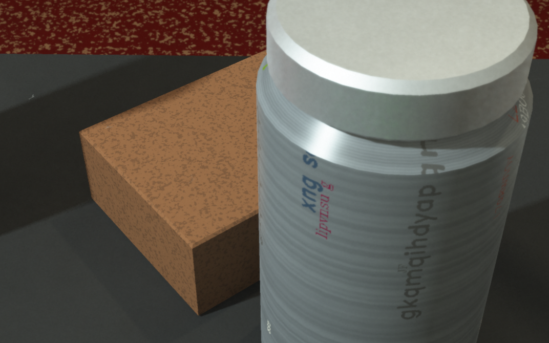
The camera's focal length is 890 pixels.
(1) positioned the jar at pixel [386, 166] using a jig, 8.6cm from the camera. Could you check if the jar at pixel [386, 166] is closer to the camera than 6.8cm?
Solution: no
